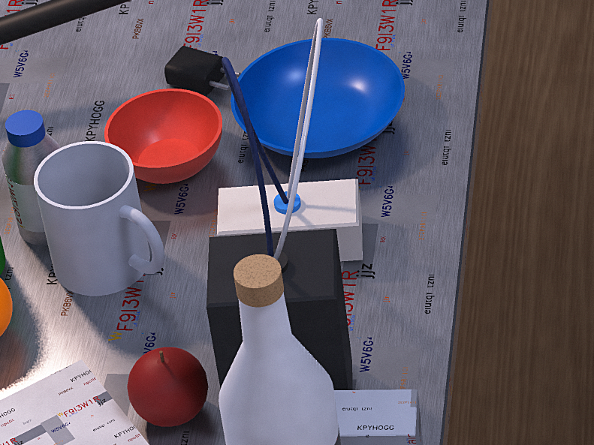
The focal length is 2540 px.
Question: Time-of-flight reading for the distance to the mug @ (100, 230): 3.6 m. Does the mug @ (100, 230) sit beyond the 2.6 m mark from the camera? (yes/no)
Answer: Yes.

